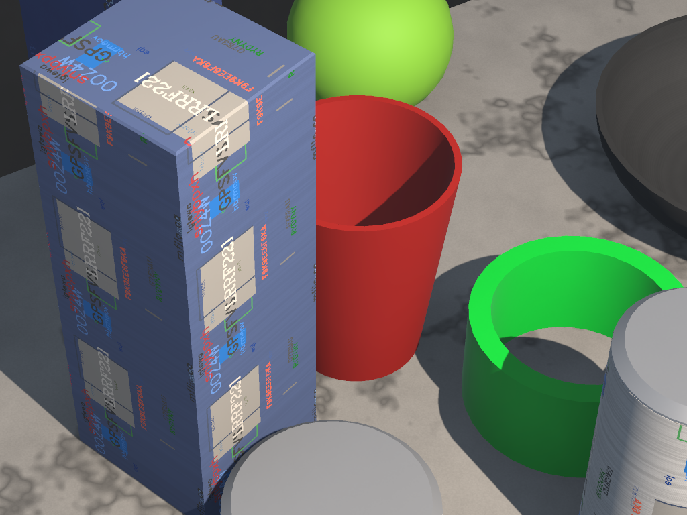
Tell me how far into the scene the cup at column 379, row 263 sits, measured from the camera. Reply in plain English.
About 64.6cm.
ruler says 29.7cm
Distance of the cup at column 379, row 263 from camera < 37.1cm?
yep
